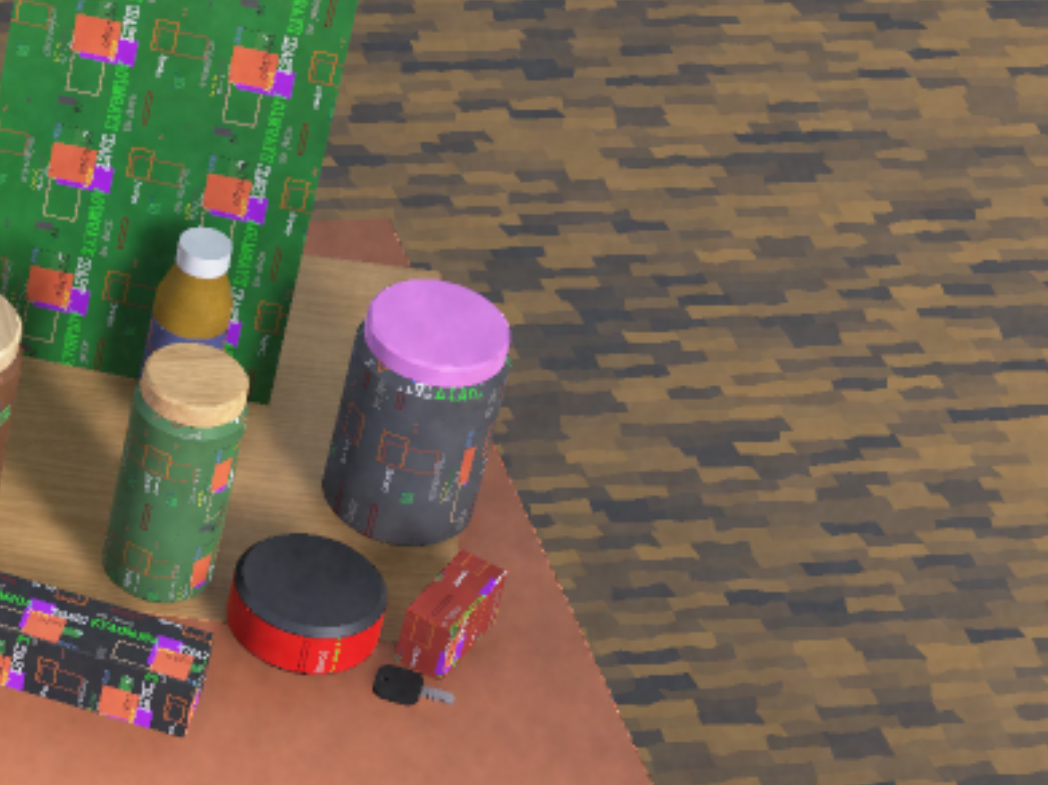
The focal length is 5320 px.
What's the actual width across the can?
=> 8 cm
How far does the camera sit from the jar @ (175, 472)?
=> 285 cm
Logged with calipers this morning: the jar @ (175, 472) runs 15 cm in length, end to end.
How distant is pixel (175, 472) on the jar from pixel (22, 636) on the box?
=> 12 cm
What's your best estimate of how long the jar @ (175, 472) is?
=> 15 cm
